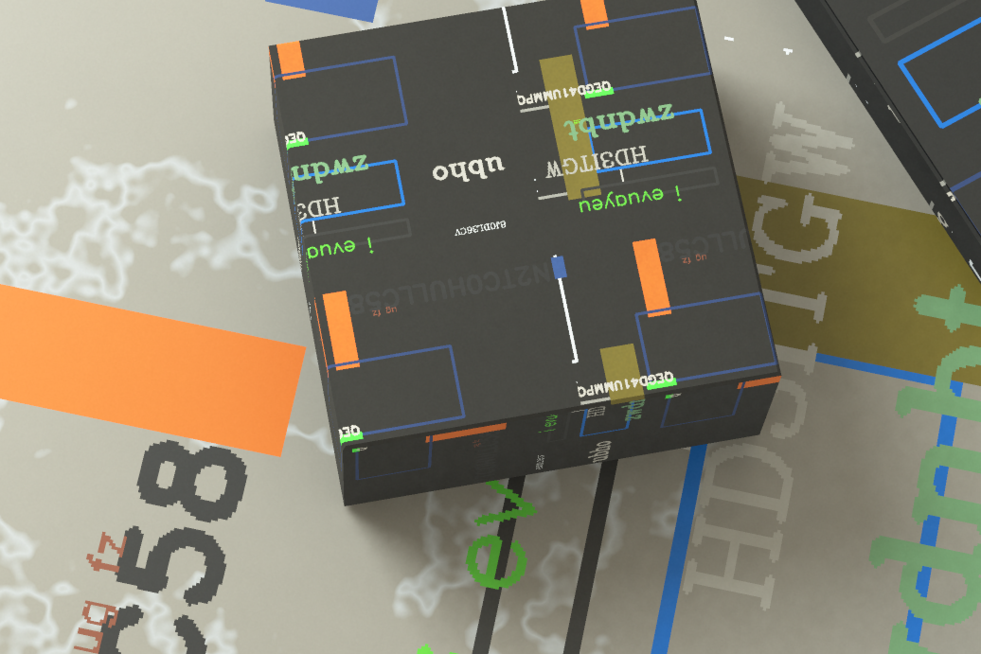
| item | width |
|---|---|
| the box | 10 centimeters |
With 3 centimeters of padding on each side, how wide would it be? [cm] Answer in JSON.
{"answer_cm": 16}

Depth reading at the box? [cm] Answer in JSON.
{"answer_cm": 78.1}

